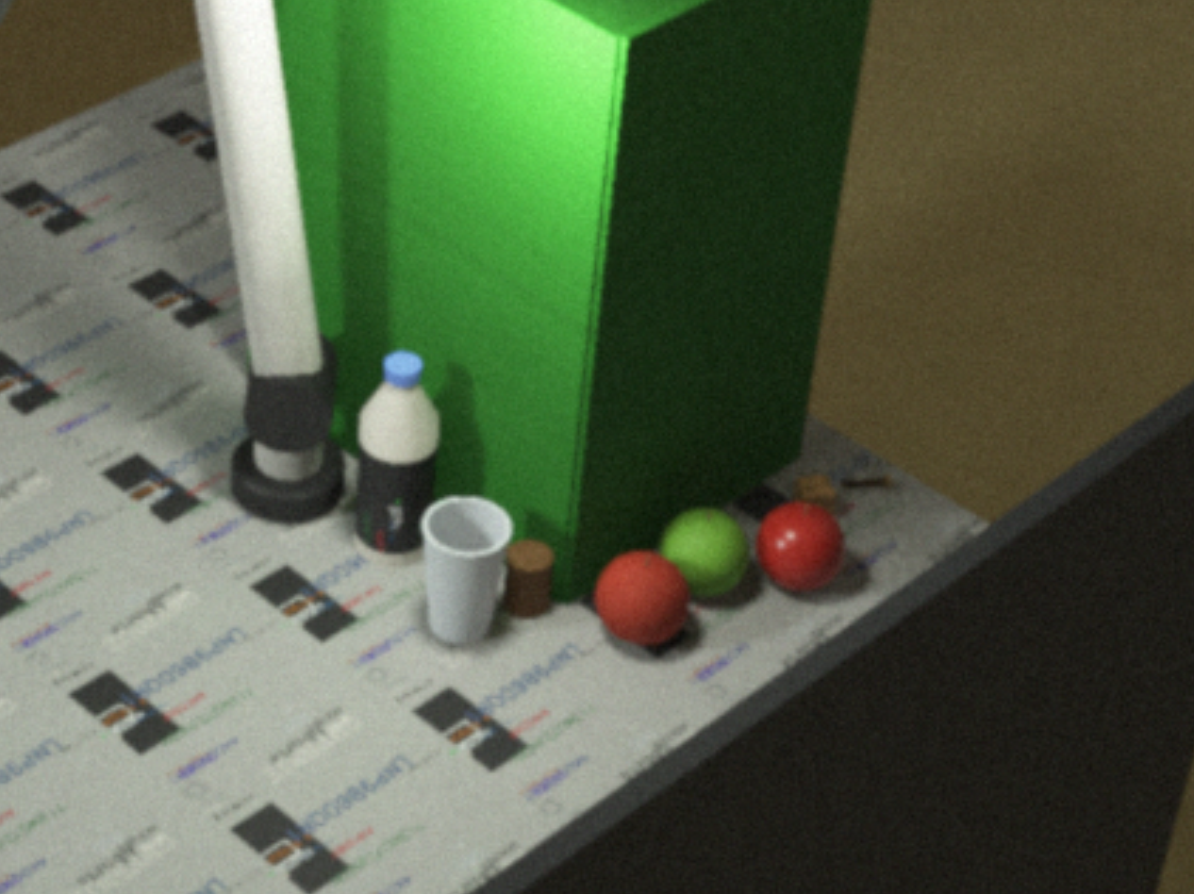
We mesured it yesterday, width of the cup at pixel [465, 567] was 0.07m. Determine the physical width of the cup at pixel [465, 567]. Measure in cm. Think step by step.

True span ≈ 7.0 cm (from the question)
There's nothing to calculate: the width is 7.0 cm.
